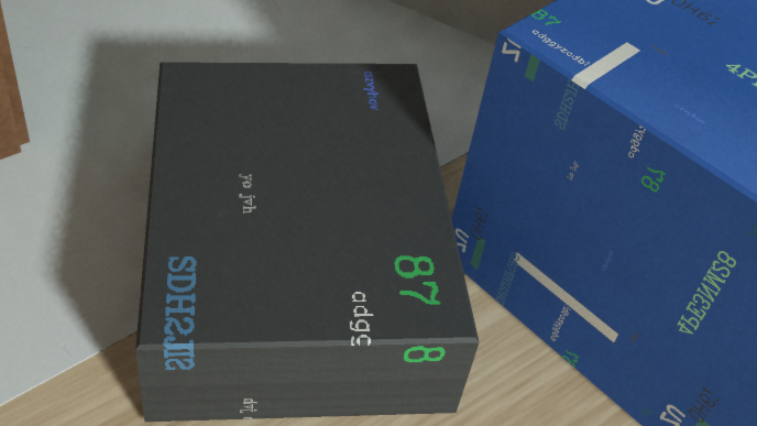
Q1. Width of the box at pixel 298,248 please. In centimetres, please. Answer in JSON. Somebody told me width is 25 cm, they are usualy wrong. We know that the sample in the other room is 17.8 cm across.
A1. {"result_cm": 6.9}

